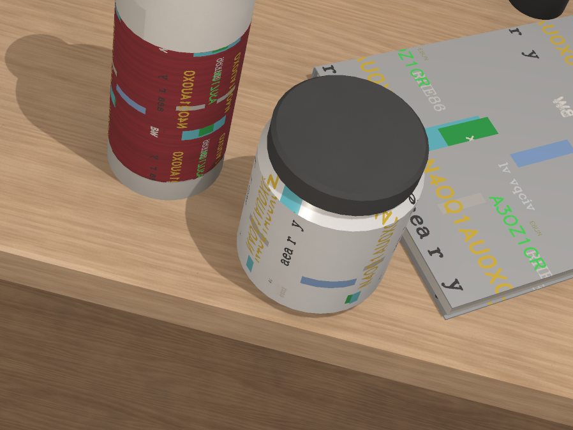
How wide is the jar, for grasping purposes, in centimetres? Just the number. 7.3
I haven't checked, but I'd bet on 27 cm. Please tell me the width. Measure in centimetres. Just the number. 7.3
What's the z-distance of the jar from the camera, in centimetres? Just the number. 42.3
